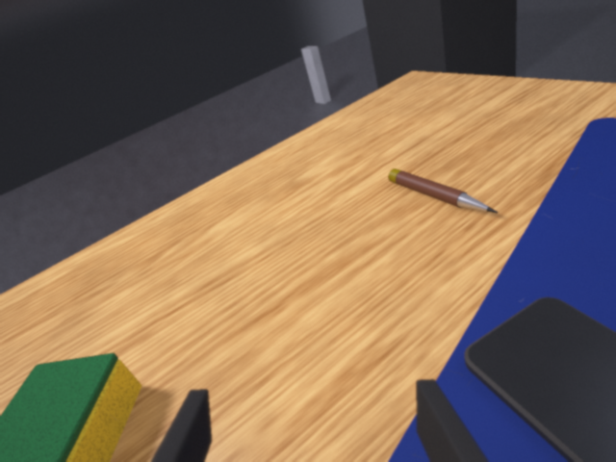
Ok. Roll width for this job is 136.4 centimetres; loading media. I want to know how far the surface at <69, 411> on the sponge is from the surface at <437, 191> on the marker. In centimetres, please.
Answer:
The segment joining the surface at <69, 411> on the sponge and the surface at <437, 191> on the marker has a length of 30.9 centimetres.
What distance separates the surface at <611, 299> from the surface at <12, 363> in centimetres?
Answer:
The distance from the surface at <611, 299> to the surface at <12, 363> is 44.5 centimetres.
